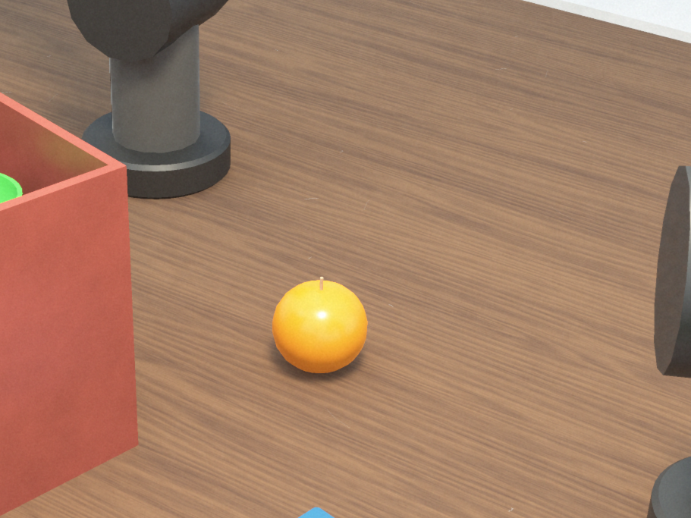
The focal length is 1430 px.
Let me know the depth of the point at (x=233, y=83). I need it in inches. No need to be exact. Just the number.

61

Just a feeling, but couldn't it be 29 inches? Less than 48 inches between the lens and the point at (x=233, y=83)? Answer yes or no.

No

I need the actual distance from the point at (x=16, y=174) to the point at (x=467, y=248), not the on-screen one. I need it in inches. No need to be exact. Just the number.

17

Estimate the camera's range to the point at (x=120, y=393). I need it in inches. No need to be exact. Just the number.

38

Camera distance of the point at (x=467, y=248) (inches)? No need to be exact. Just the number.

50

